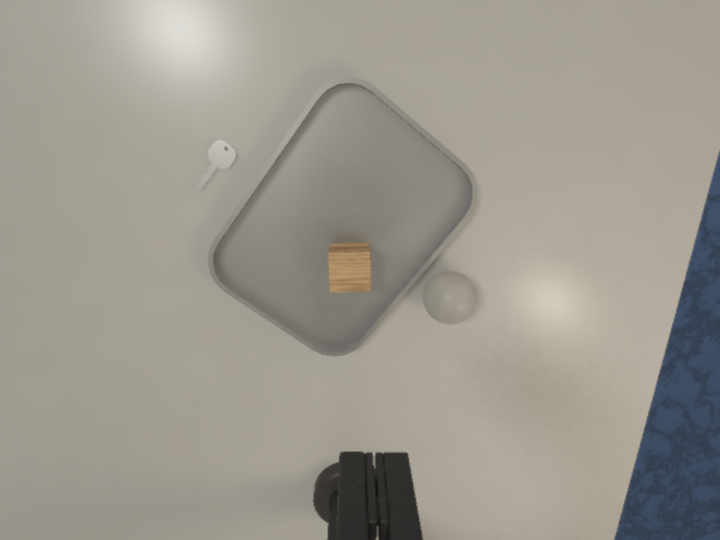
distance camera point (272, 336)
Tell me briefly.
About 0.451 m from the camera.
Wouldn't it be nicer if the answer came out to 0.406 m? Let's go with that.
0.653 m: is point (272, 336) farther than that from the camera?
no
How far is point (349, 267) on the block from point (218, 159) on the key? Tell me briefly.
Approximately 0.163 m.
